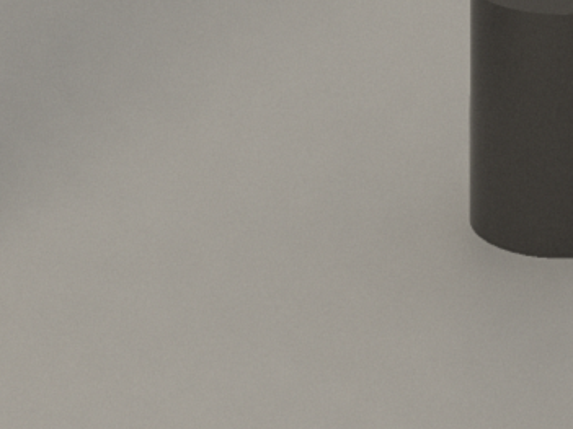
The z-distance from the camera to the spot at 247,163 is 29 cm.
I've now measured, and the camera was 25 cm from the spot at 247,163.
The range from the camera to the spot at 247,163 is 25 cm.
